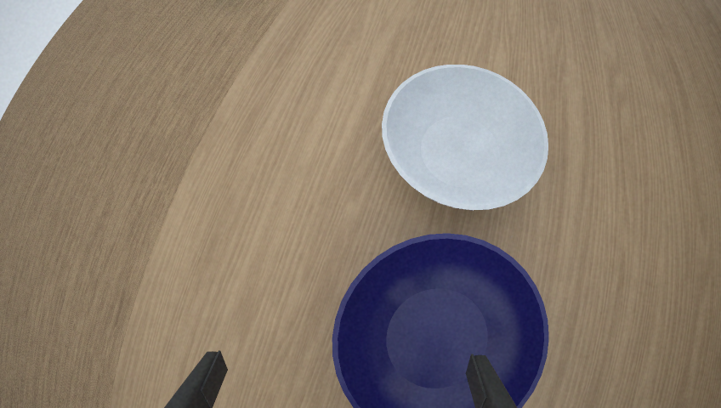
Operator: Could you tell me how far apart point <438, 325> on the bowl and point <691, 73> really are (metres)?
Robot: 0.432
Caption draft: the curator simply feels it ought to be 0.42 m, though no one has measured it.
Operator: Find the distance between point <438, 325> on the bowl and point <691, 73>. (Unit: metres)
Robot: 0.432
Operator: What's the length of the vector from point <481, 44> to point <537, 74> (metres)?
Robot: 0.058
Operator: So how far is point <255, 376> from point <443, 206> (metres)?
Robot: 0.174
